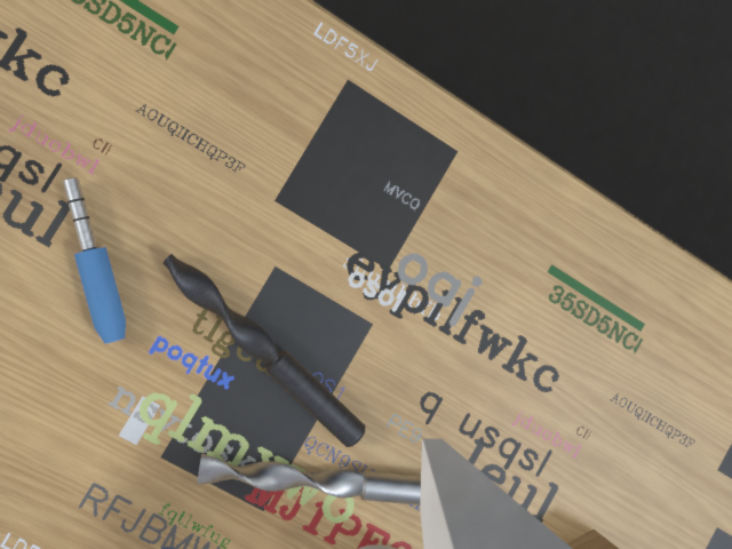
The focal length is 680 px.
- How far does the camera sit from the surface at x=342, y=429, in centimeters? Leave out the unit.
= 29
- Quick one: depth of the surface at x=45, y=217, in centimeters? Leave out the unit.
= 28
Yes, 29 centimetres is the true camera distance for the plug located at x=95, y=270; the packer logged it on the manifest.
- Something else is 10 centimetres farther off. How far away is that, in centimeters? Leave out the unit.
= 39
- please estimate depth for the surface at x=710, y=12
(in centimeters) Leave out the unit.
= 74
